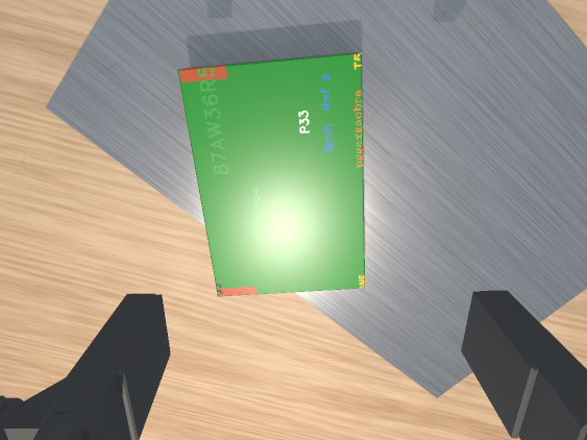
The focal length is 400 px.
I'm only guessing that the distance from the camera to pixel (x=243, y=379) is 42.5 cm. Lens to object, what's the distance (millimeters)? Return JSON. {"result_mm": 388}
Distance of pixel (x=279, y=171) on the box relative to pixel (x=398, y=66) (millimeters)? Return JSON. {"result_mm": 108}
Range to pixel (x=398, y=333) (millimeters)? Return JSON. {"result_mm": 362}
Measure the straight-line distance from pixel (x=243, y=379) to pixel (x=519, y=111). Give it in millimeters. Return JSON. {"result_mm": 325}
